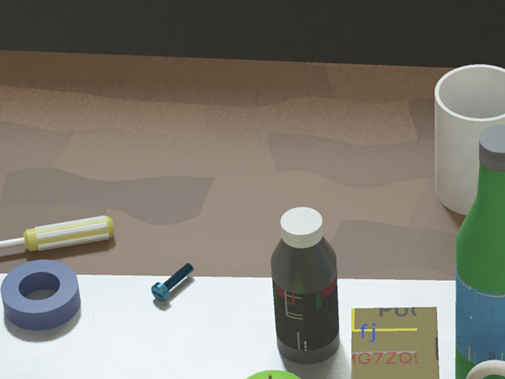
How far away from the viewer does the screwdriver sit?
169cm
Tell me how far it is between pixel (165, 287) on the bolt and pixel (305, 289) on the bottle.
15cm
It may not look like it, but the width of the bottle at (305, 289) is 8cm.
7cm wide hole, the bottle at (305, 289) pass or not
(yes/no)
no
